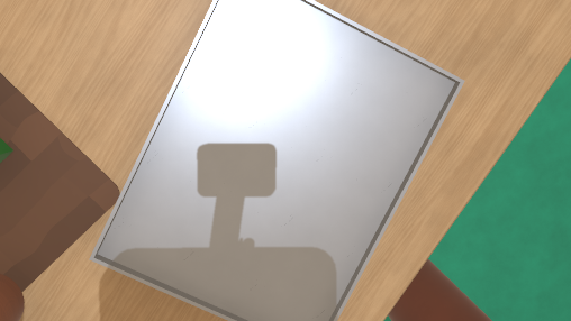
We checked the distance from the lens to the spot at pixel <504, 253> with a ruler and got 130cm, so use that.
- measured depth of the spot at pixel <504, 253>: 130cm
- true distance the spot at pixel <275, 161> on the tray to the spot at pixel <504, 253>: 99.6cm
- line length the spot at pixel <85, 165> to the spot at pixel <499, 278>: 113.6cm
